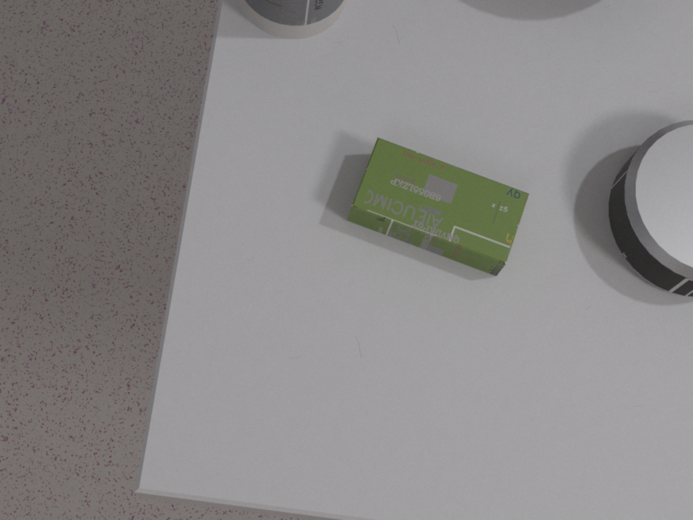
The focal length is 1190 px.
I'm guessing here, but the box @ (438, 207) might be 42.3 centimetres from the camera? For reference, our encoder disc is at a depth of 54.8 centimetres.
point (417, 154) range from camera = 58.7 centimetres
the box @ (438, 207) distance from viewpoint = 58 centimetres
